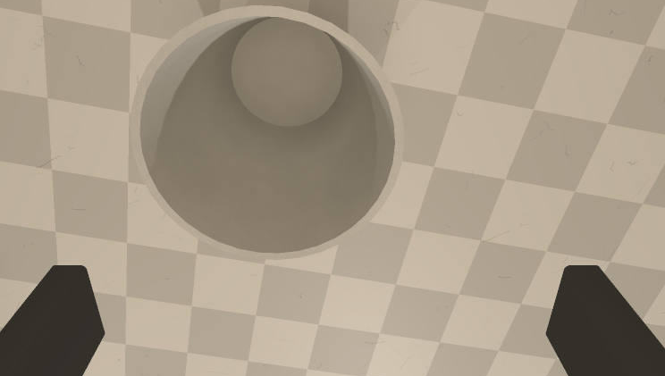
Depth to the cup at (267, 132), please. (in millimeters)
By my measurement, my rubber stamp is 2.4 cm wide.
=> 248 millimetres
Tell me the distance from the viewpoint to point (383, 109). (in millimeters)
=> 167 millimetres
